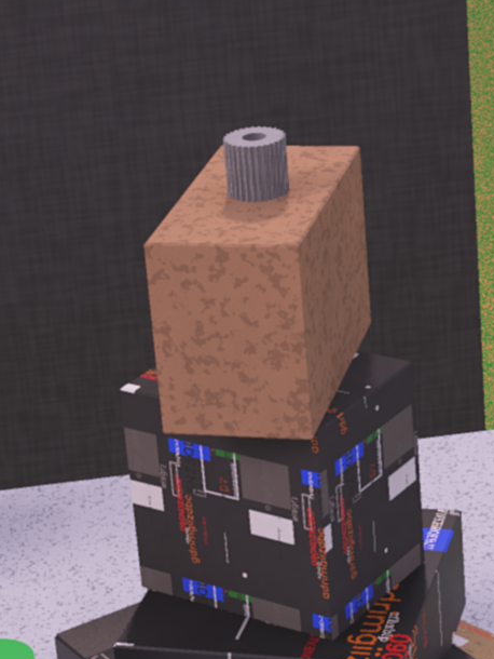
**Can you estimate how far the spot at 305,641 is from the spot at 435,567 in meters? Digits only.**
0.07

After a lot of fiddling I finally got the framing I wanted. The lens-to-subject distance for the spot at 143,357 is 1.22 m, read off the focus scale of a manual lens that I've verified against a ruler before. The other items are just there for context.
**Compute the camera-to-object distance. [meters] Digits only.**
1.22

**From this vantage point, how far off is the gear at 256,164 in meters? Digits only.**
0.77

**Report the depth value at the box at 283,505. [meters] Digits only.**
0.78

